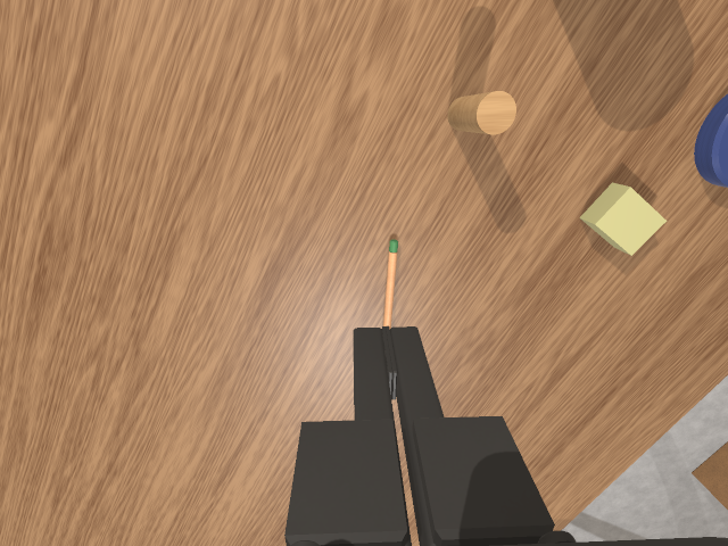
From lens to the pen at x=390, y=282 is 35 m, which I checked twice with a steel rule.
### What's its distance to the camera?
That 35 m doesn't fit this picture. I'd estimate 35.3 cm.

